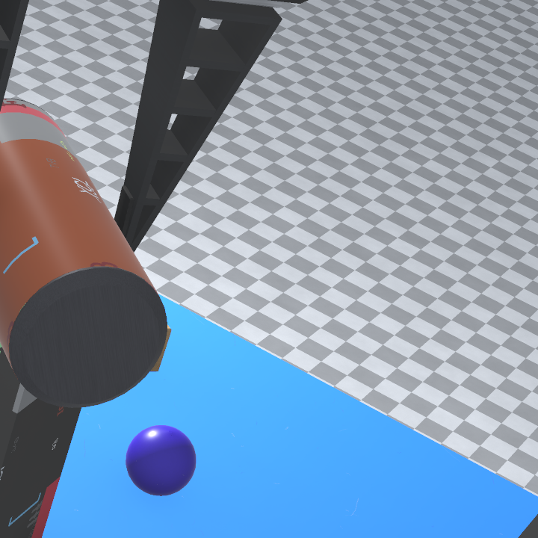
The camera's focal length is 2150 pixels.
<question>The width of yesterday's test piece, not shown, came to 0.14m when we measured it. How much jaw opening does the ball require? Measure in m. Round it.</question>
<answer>0.04</answer>
